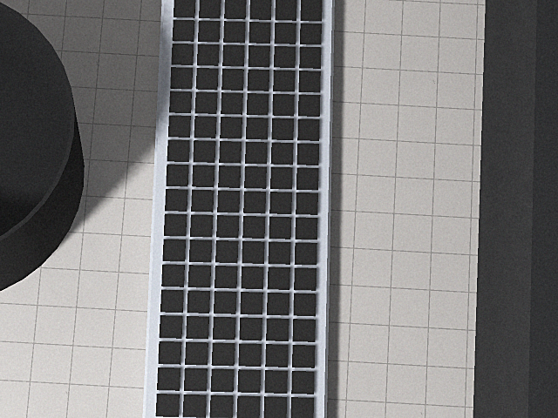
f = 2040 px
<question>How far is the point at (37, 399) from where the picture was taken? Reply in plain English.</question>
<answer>Roughly 1.45 m from the viewpoint.</answer>
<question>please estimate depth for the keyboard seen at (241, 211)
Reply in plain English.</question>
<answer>Approximately 1.48 m.</answer>
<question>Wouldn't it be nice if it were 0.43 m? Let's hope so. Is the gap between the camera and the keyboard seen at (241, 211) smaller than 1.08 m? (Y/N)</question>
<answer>N</answer>
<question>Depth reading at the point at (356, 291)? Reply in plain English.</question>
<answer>That's 1.48 m.</answer>
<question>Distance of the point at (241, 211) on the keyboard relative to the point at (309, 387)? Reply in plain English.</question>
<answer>Somewhere around 0.14 m.</answer>
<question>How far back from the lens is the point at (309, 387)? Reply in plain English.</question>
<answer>Around 1.44 m.</answer>
